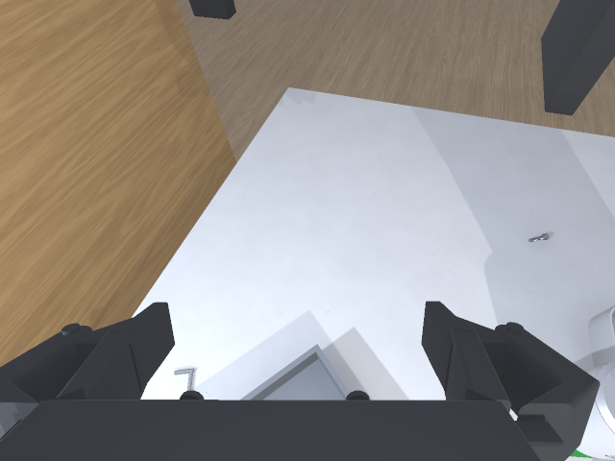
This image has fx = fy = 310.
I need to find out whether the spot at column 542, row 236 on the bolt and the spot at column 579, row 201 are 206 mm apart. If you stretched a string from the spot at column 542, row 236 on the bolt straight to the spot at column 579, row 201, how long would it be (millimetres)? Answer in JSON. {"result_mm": 107}
